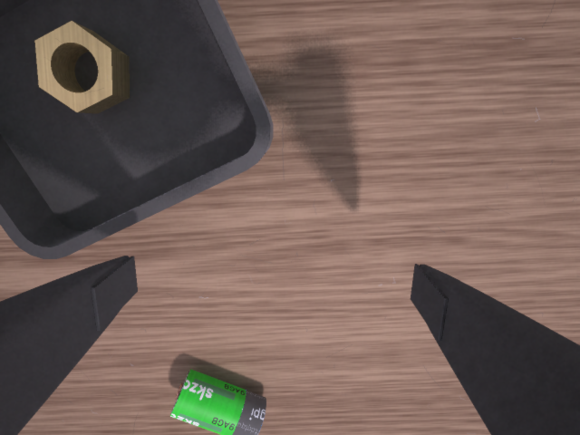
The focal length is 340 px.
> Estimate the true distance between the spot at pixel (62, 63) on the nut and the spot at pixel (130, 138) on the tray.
4.1 cm
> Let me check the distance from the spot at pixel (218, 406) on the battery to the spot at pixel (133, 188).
12.9 cm
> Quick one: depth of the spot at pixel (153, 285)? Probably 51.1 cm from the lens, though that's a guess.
19.5 cm
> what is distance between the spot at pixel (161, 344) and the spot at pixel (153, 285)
4 cm
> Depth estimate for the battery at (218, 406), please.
19 cm
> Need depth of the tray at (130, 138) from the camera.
17.1 cm
